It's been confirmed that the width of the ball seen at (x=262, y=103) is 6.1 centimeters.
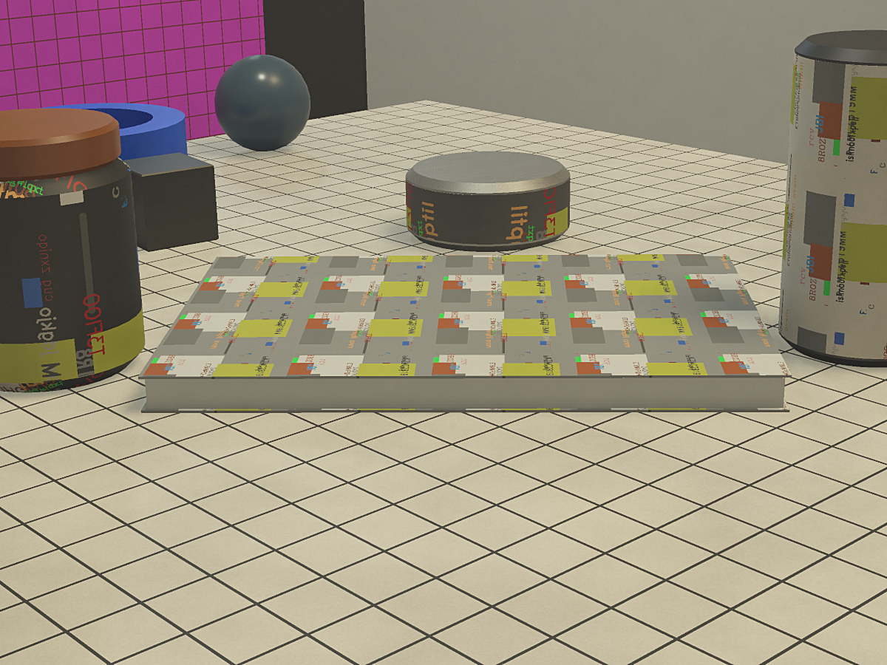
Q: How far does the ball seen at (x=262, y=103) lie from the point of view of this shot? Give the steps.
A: Real size = 6.1 cm, as given
Edge pixels: (214, 103), (310, 103)
Size in pixels = 310 - 214 = 96 px
Focal length ≈ 1500 px
Distance = focal length · real size / size in pixels = 1500 · 6.1 / 96 = 95.3 cm
